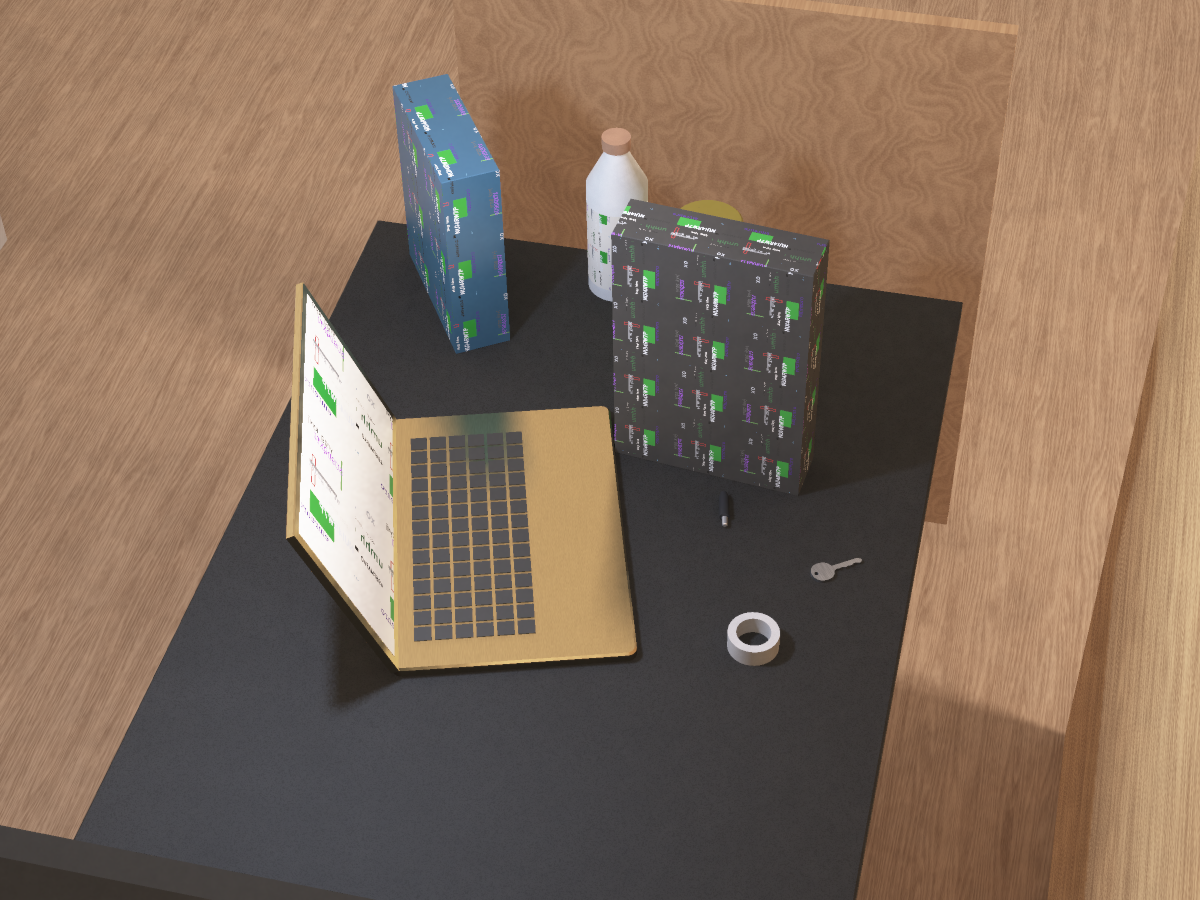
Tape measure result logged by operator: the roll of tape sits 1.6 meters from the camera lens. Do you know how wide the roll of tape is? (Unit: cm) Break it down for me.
Depth = 160.0 cm, as given
Endpoints: (727, 639), (779, 639)
Apparent span = 779 - 727 = 52 px
Focal length ≈ 2130 px
Physical span = depth × apparent span / focal length = 160.0 × 52 / 2130 = 3.9 cm
